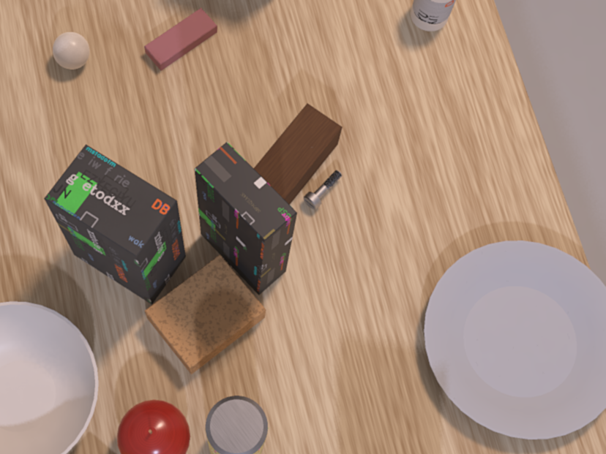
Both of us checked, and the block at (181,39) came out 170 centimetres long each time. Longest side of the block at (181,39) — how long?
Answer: I think there's been a mix-up: it looks like 8.1 centimetres, not 170 centimetres.
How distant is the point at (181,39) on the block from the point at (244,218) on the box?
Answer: About 32.1 centimetres.
